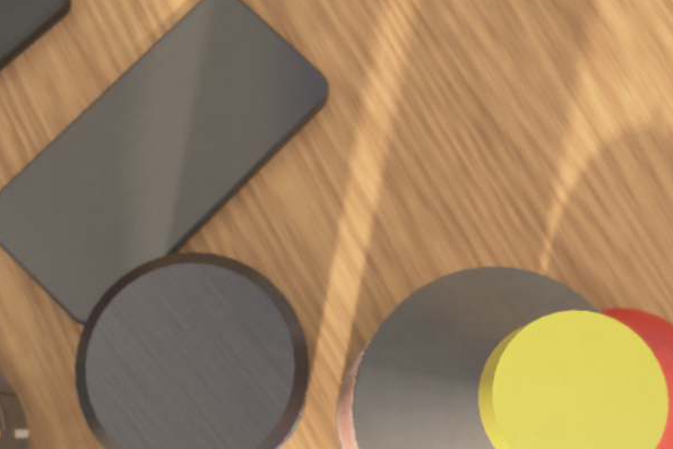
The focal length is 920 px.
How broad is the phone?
2.8in
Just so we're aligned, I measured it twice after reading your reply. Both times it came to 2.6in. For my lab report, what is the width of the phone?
2.6in
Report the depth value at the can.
9.3in
